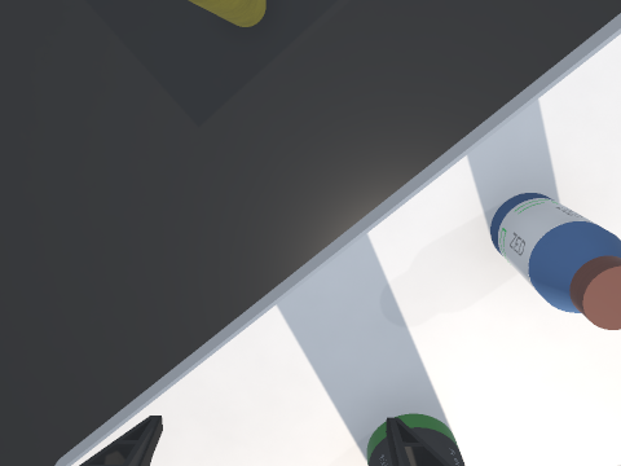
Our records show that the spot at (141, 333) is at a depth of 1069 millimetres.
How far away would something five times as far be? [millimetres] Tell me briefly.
That comes to 5345 millimetres.
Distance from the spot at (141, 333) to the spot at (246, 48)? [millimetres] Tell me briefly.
I get 582 millimetres.
